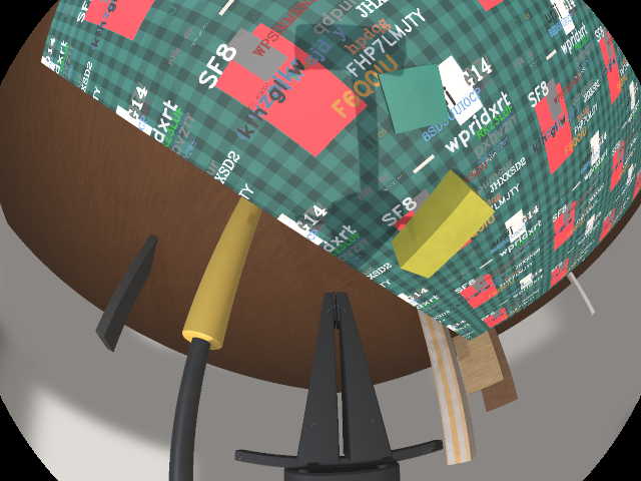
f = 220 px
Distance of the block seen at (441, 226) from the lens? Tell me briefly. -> 16.2 cm or so.
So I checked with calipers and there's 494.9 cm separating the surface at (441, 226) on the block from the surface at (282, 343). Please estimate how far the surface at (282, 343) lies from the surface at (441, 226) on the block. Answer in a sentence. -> The answer is 494.9 cm.
